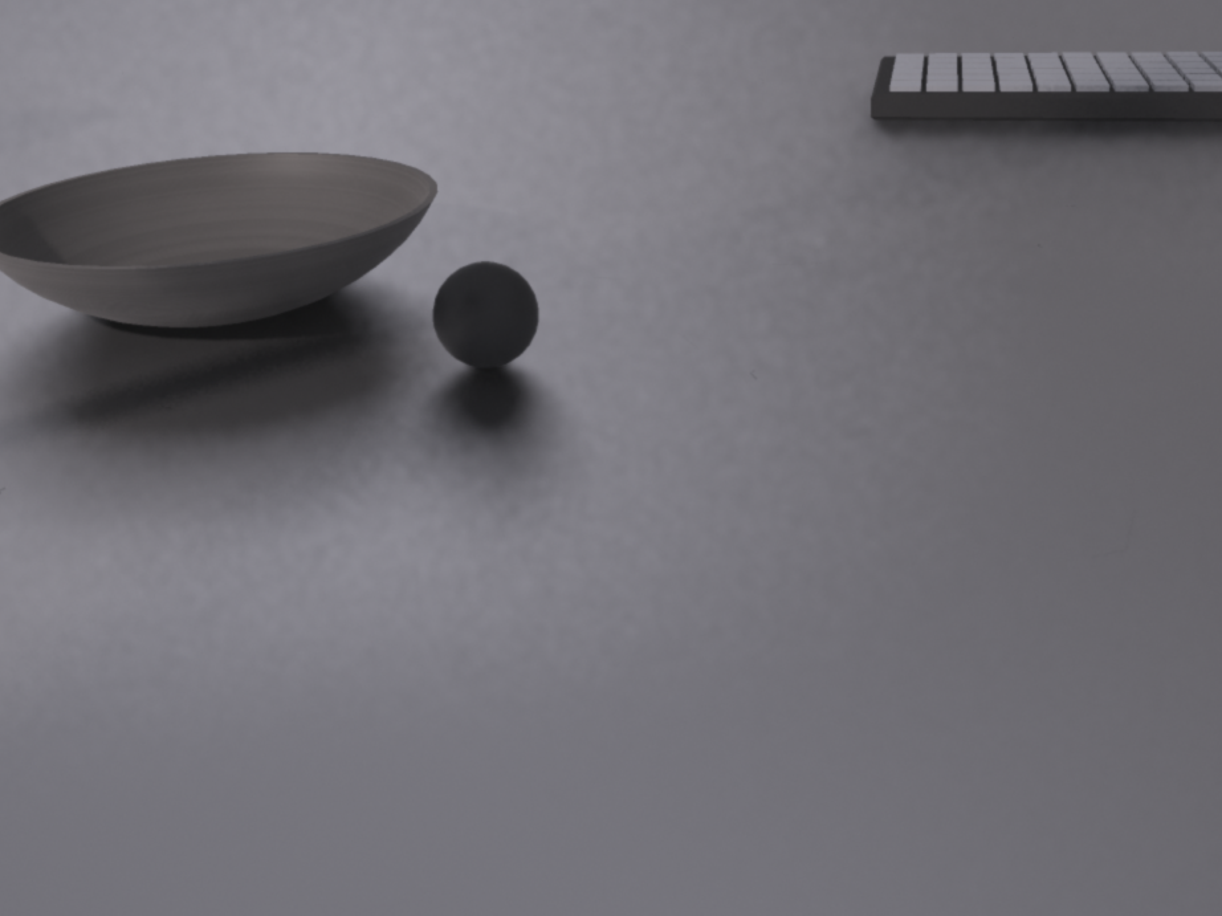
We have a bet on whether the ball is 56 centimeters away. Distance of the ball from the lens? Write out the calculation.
Physical size ≈ 3.2 cm
Endpoints: (448, 352), (523, 278)
Size in pixels = √((523 − 448)² + (352 − 278)²) = 105 px
Focal length ≈ 1480 px
Distance = focal length × physical size ÷ size in pixels = 1480 × 3.2 ÷ 105 = 45.1 cm
